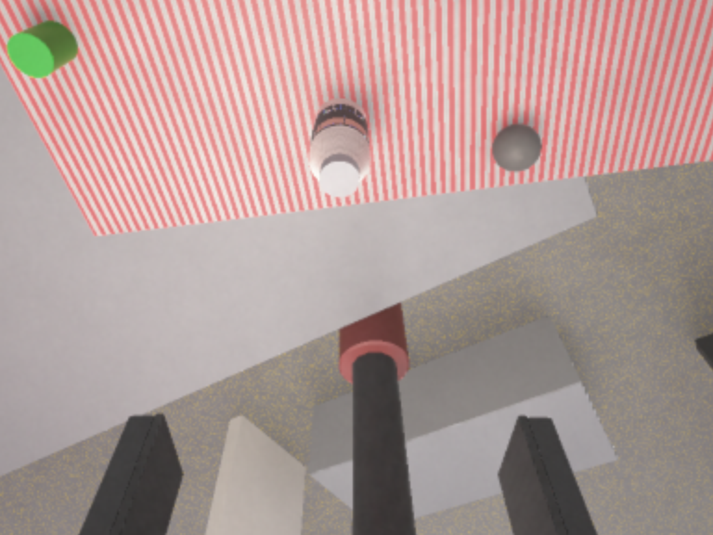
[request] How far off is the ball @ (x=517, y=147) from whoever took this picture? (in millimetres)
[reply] 417 mm
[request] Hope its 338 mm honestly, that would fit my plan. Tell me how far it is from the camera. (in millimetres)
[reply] 417 mm
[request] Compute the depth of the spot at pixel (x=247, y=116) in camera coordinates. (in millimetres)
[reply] 436 mm
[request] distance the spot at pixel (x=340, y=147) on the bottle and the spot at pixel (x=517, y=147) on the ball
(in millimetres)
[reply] 160 mm
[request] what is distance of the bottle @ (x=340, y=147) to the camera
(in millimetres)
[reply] 364 mm
